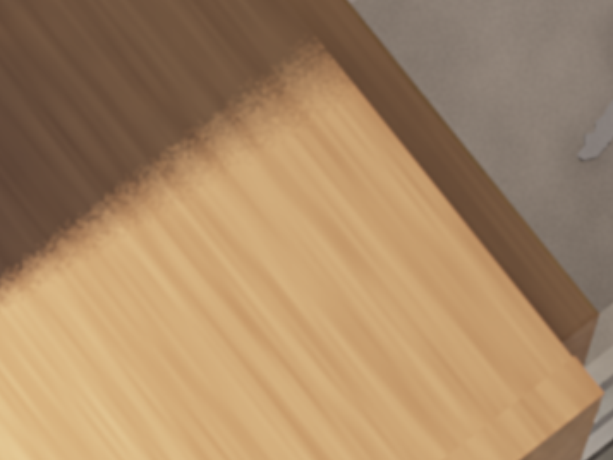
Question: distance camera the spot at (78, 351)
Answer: 89.1 cm.

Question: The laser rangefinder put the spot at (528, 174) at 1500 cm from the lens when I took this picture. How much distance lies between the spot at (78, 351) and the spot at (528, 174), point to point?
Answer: 21.9 cm.

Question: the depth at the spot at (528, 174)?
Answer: About 108 cm, going by the photo. Is 1500 cm a typo?

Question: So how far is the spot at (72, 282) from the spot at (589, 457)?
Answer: 41.5 cm.

